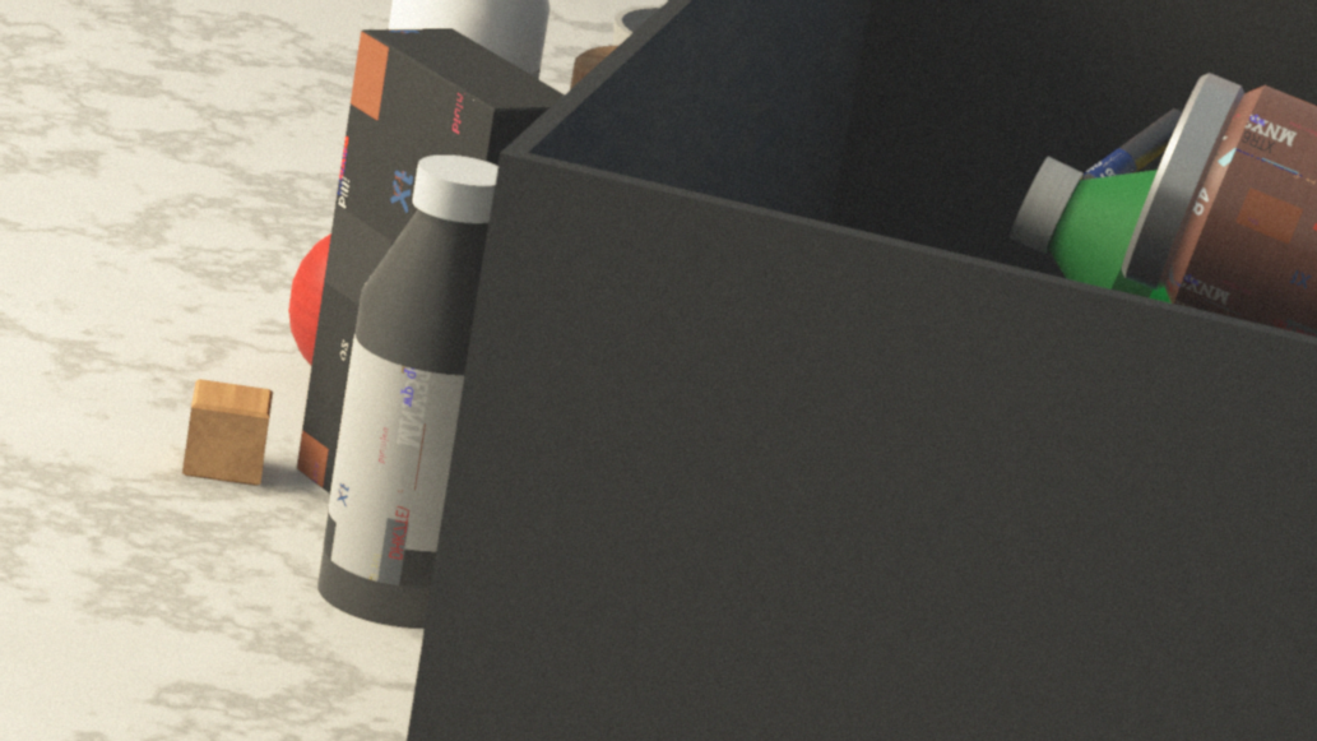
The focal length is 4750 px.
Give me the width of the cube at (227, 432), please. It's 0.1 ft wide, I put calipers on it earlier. 0.1 ft
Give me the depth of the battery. 6.3 ft
